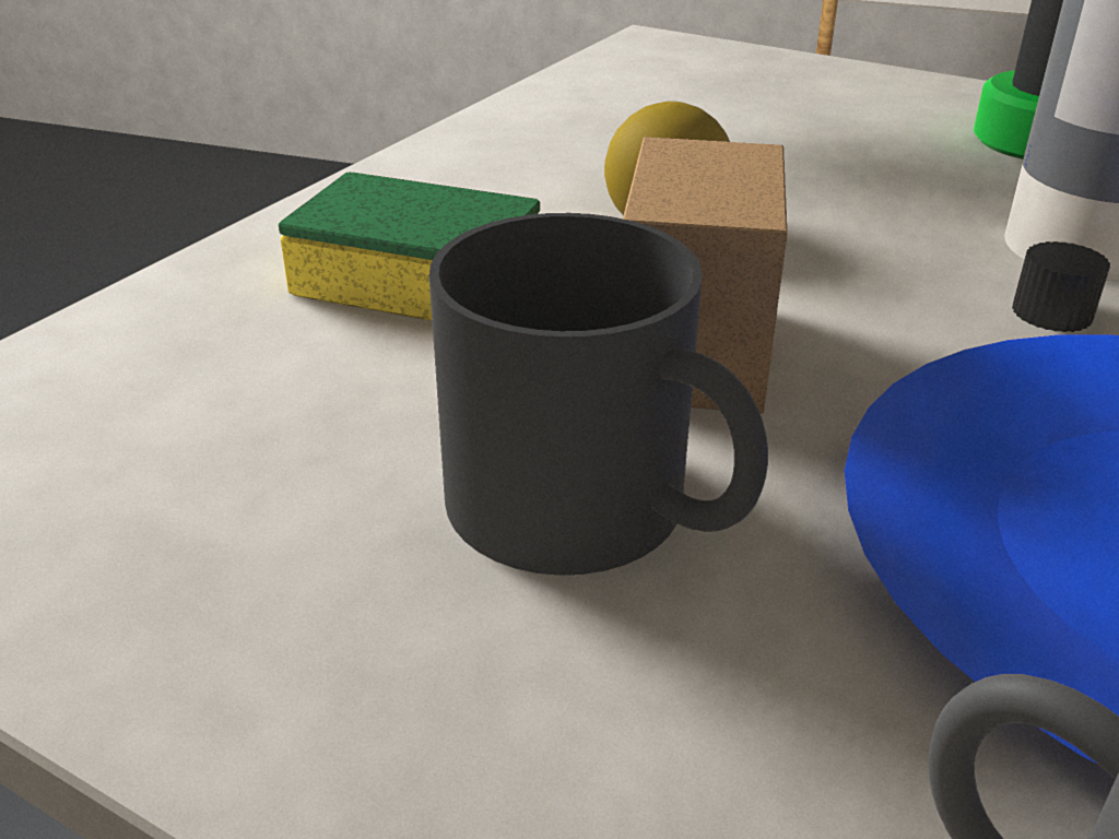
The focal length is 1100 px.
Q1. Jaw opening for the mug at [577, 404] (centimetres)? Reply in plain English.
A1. Around 9.7 centimetres, I'd say.

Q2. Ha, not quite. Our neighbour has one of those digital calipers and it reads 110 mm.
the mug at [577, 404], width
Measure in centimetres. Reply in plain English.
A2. 11 centimetres

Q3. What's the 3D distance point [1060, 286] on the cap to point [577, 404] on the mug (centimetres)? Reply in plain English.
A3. Straight line: 31 centimetres.

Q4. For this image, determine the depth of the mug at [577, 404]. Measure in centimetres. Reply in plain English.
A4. Depth: 36.8 centimetres.

